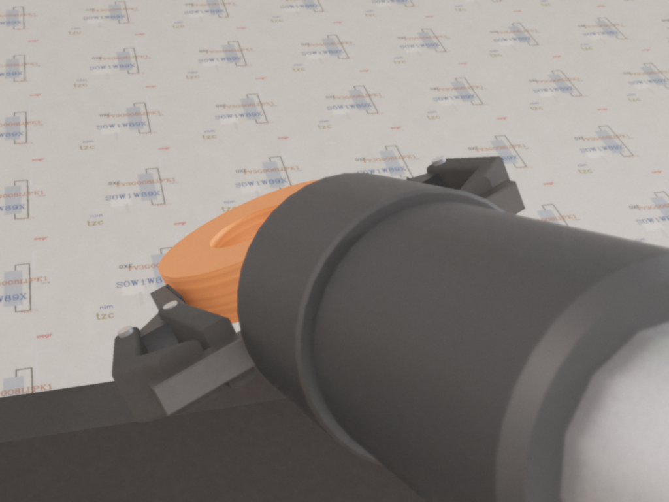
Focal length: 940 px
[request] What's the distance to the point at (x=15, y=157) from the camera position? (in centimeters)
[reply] About 208.8 cm.
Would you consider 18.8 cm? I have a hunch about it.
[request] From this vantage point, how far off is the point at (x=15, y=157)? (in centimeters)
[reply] About 208.8 cm.
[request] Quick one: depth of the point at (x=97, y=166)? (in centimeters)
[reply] About 208.2 cm.
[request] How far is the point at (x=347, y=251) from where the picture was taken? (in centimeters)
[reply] About 20.7 cm.
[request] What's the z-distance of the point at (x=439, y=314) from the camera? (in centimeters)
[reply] About 16.1 cm.
